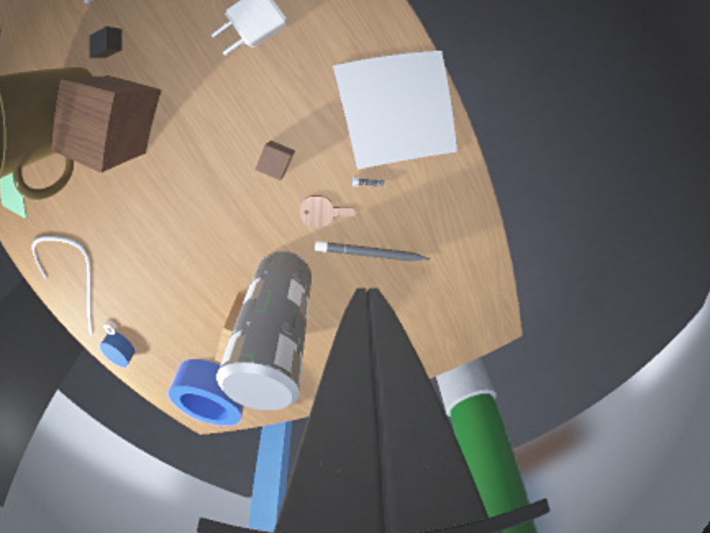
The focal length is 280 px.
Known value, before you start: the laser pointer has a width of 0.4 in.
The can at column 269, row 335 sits 6.5 in from the camera.
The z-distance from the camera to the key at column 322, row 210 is 9.2 in.
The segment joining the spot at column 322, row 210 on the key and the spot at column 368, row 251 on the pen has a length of 2.2 in.
